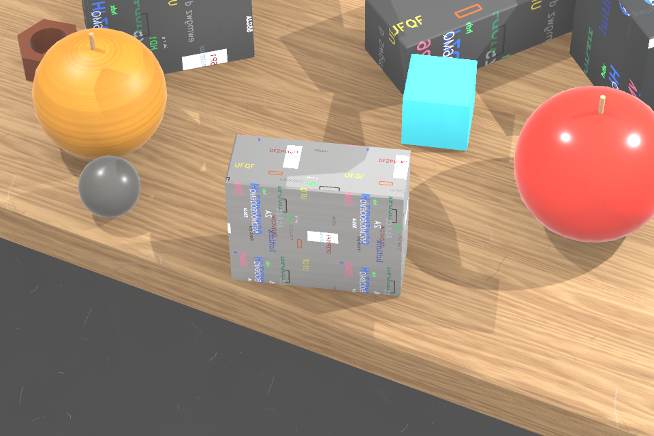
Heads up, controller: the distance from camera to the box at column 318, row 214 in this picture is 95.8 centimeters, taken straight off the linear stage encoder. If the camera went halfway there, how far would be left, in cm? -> 47.9 cm
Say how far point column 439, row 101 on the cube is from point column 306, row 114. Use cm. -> around 9 cm
